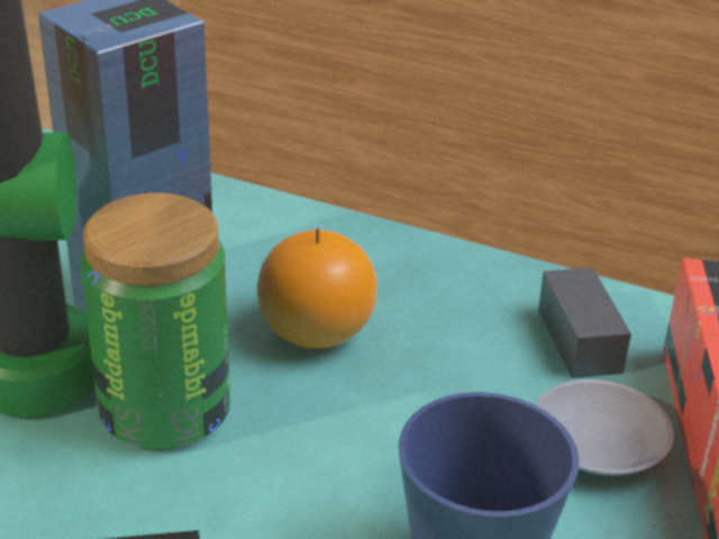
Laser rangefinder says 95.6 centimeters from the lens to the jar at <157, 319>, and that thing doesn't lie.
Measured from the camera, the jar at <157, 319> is 95.6 centimeters away.
